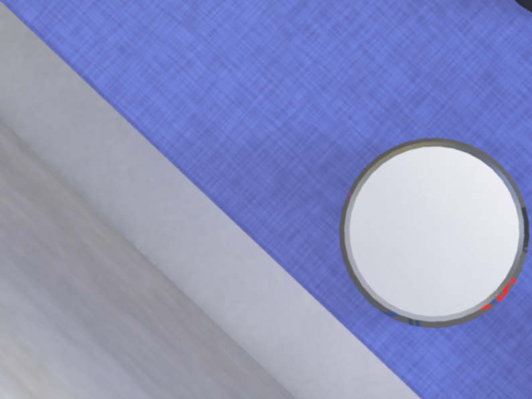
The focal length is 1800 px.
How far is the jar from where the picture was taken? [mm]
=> 659 mm
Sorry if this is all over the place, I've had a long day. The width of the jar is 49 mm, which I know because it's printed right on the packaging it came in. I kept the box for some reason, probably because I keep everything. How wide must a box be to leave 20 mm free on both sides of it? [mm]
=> 89 mm
